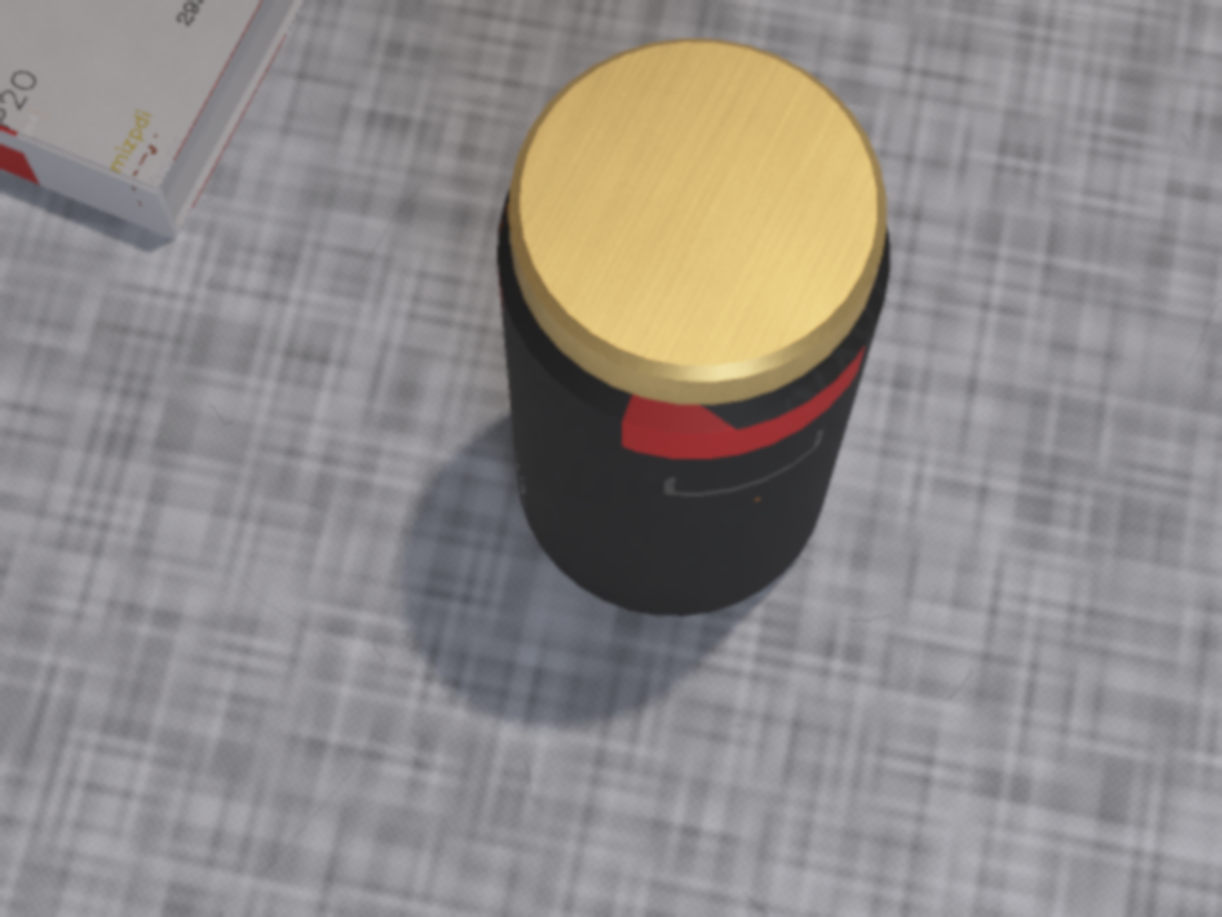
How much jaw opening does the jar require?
0.068m
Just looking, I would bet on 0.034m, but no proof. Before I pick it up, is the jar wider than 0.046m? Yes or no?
yes
